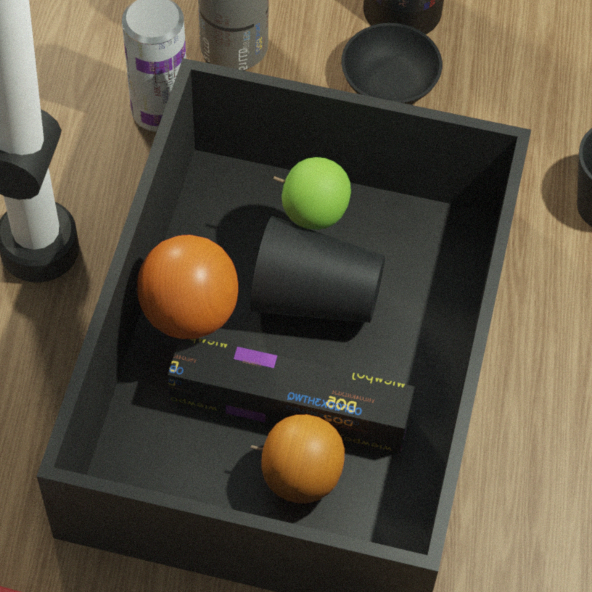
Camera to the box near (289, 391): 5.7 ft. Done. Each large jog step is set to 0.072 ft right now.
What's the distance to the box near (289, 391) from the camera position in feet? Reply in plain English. I'll go with the given 5.7 ft.
